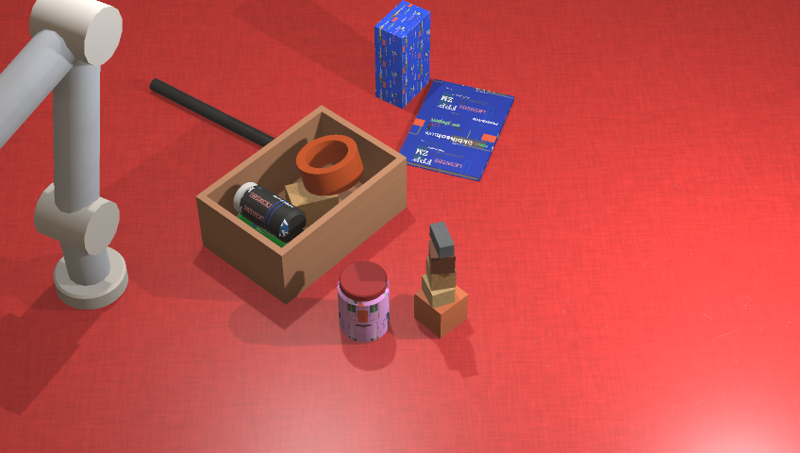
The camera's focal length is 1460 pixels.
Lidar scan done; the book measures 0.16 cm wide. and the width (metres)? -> 0.16 cm can't be right. It looks like about 0.16m.
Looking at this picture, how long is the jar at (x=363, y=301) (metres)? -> 0.13m
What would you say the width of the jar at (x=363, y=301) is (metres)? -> 0.08m
